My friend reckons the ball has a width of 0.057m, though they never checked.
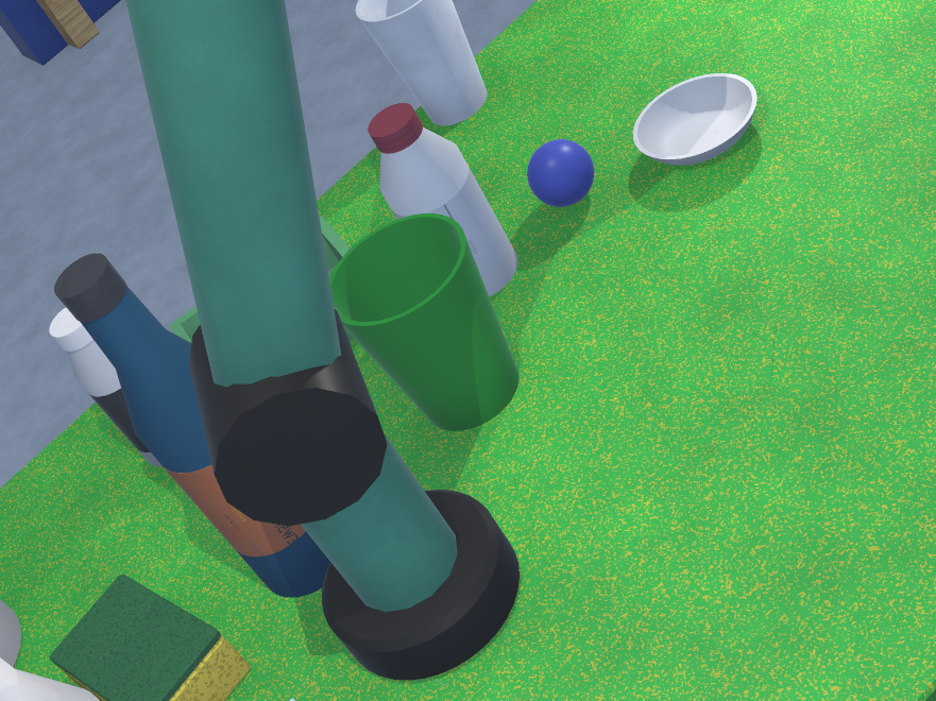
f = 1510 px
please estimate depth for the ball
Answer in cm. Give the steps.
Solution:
Physical size ≈ 4.2 cm
Edge pixels: (537, 149), (584, 196)
Size in the image = √((584 - 537)² + (196 - 149)²) = 66 px
Depth = focal length × physical size / size in the image = 1510 × 4.2 / 66 = 96.1 cm
